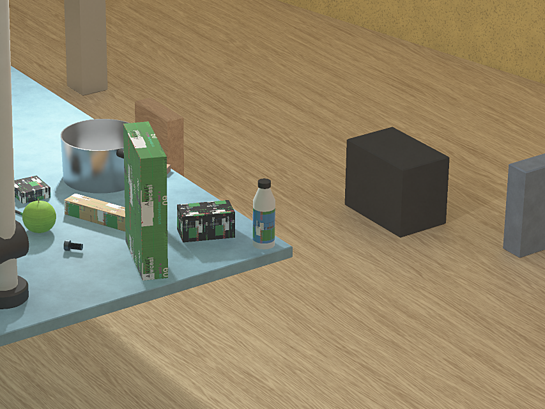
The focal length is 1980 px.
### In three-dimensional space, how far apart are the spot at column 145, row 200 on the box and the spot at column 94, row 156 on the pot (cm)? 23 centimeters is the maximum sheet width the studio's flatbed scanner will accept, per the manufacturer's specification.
49 centimeters

